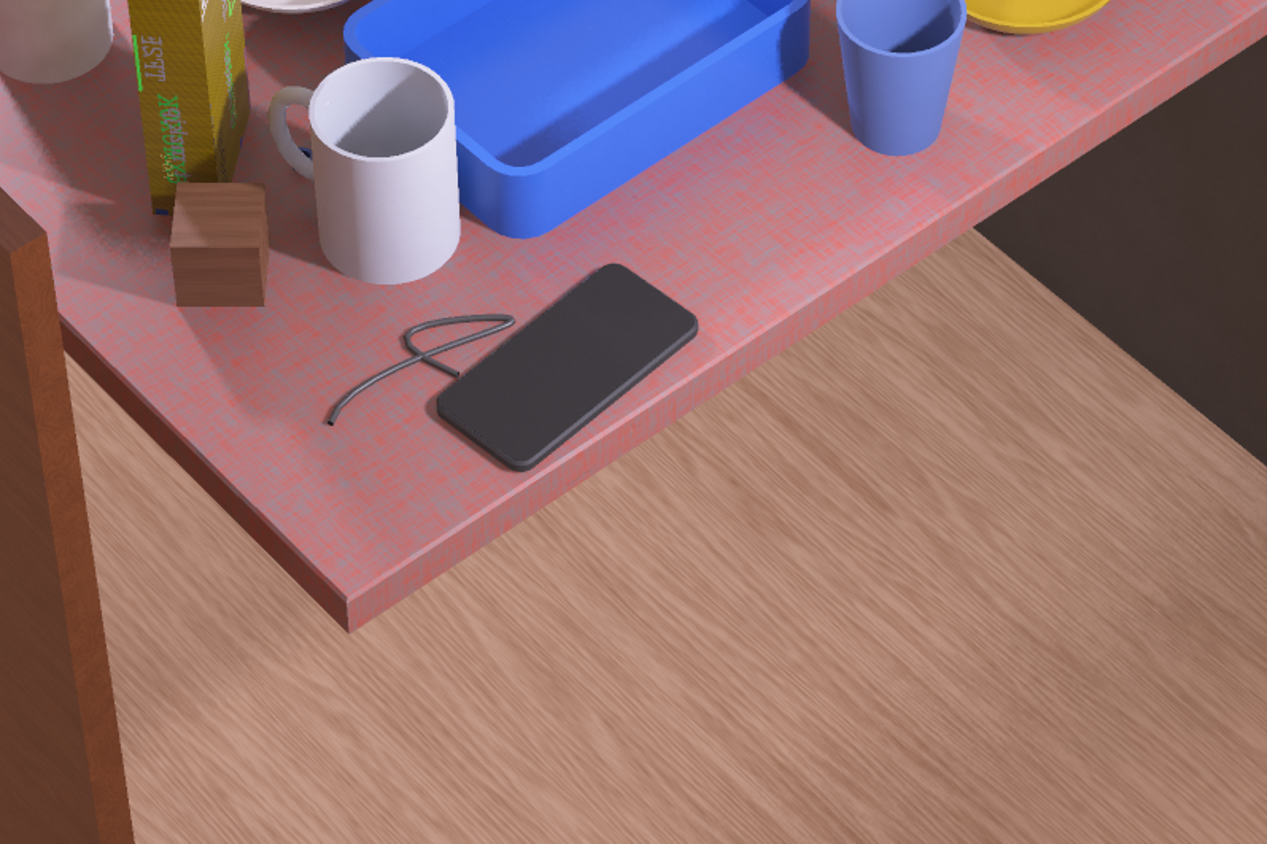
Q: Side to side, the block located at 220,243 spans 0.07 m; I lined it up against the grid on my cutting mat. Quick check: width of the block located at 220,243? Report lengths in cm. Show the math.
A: Physical size: about 7.0 cm (as stated)
Answer: 7.0 cm
